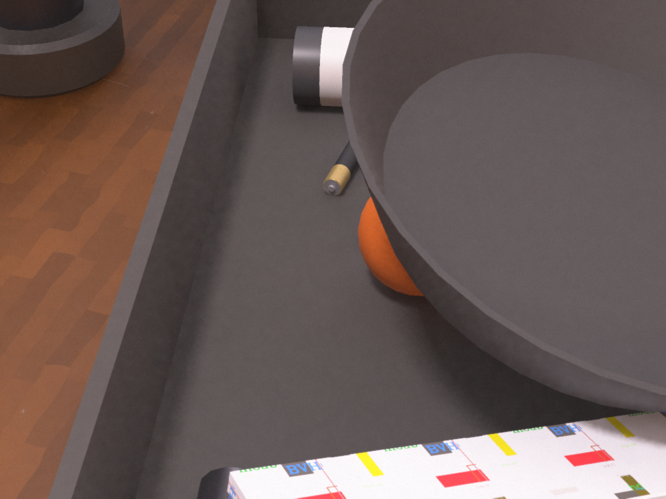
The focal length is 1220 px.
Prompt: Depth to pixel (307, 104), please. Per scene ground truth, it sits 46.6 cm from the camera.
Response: 46.6 cm.

